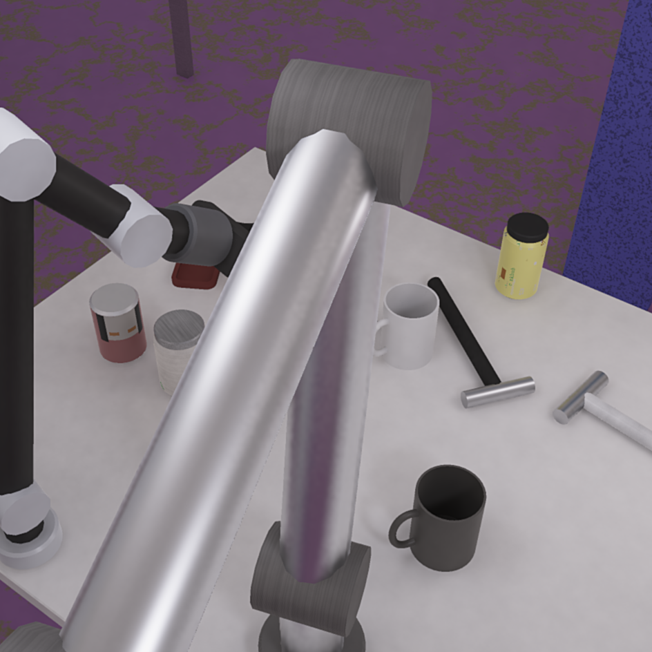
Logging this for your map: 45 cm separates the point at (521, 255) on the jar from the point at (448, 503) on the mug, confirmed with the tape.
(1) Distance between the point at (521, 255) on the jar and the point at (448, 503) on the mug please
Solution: 45 cm
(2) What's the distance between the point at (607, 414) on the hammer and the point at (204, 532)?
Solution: 92.7 cm
